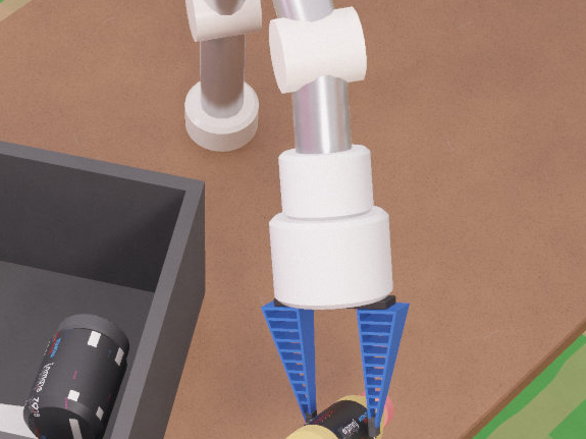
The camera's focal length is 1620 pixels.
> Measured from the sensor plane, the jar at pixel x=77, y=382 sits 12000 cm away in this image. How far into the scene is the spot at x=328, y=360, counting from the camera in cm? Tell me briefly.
138.7 cm, roughly.
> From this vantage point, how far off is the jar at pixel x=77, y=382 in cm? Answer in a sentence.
That 12000 cm doesn't fit this picture. I'd estimate 122.8 cm.
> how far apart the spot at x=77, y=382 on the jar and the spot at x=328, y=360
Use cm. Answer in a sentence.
They're about 25.2 cm apart.
